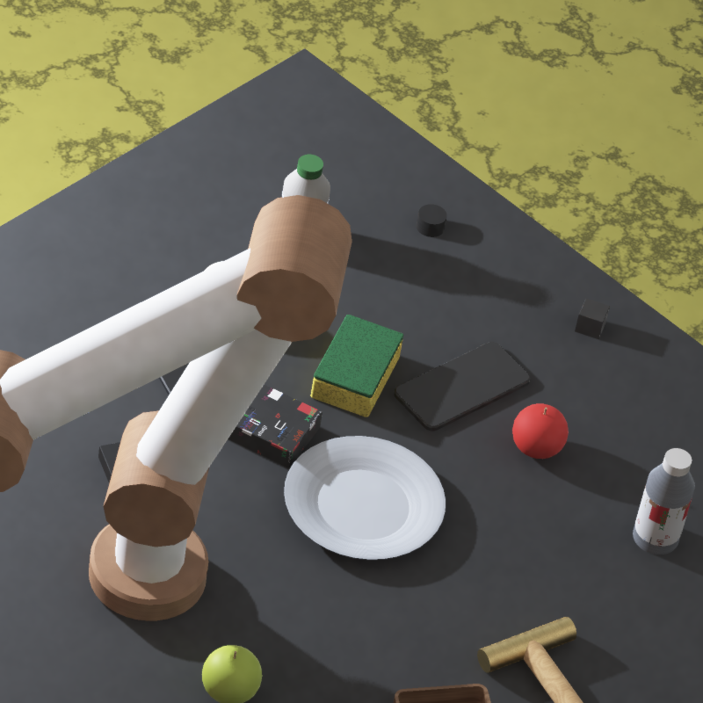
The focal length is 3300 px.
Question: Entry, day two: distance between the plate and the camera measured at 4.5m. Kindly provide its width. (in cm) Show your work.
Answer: Depth: about 450.0 cm, as given
Opposite edges: (285, 497), (445, 497)
Apparent size = 445 - 285 = 160 px
Actual size = depth * apparent size / focal length = 450.0 * 160 / 3300 = 21.8 cm
